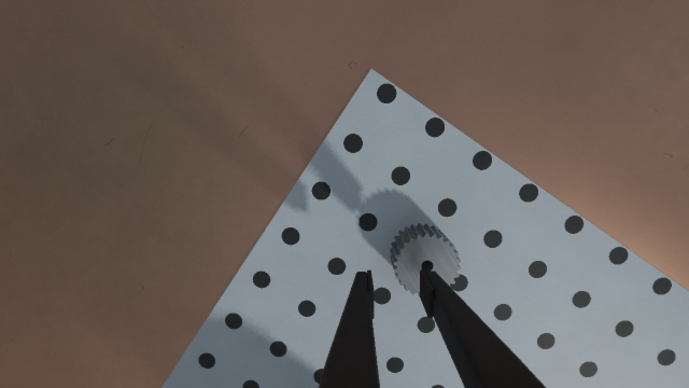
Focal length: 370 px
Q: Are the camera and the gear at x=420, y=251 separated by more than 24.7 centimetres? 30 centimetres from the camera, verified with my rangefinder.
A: Yes
